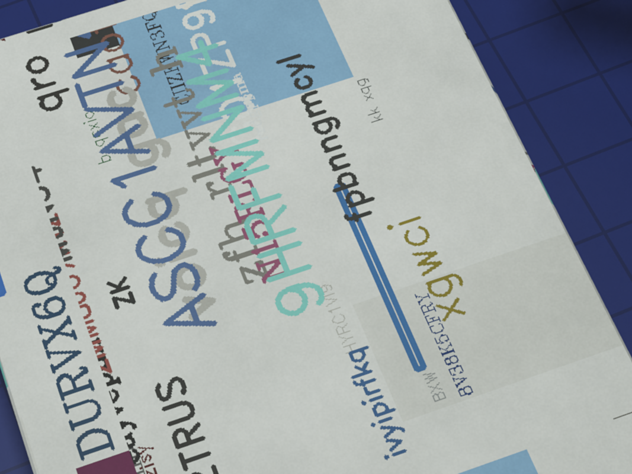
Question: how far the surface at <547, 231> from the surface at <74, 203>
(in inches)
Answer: 5.3

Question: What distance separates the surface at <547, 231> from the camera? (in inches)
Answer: 20.3

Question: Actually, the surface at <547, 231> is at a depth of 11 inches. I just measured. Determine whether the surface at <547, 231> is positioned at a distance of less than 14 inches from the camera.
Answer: yep

